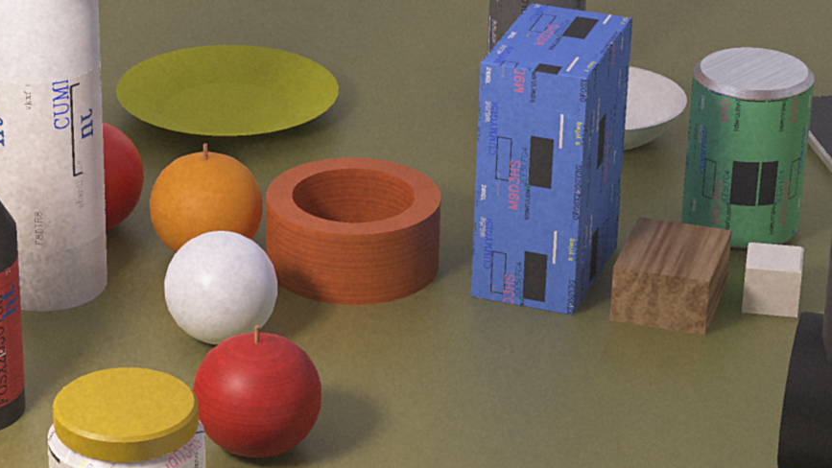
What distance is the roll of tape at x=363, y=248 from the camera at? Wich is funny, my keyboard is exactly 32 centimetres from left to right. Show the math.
Physical span ≈ 10.5 cm
Endpoints: (267, 231), (439, 231)
Span in the image = 439 - 267 = 172 px
Focal length ≈ 2840 px
Depth = focal length · physical span / span in the image = 2840 · 10.5 / 172 = 173.4 cm
